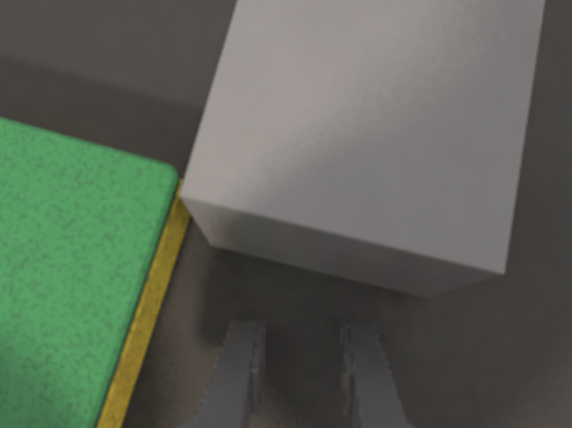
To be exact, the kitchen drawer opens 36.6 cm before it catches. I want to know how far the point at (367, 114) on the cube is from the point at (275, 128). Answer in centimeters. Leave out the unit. 1.7
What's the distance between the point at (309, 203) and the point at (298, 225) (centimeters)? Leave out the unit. 0.4
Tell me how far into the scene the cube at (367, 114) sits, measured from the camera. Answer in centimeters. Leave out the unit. 11.3
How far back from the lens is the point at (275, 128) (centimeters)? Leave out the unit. 11.2
